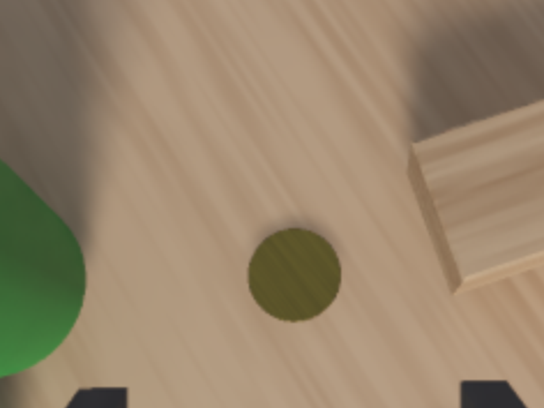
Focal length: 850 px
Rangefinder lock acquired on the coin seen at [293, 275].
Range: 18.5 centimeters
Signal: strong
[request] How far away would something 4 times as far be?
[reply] 74 centimeters
